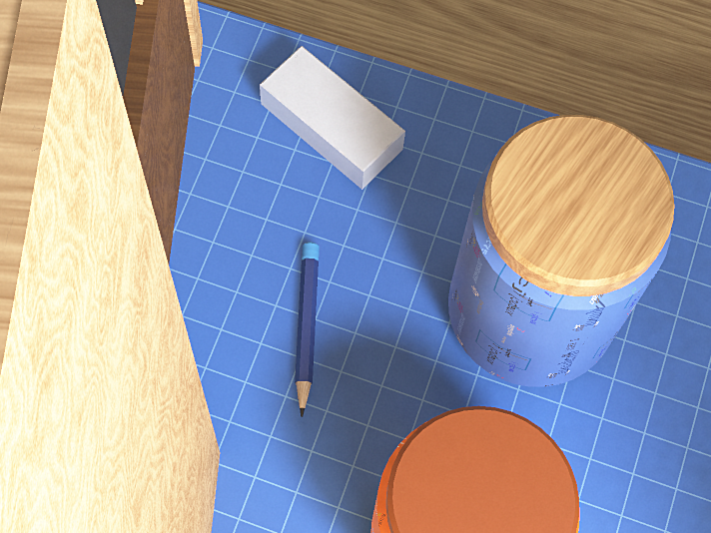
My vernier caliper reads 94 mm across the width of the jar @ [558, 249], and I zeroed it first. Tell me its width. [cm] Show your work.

Physical size ≈ 9.4 cm (as stated)
No estimate is needed, so the answer is 9.4 cm.
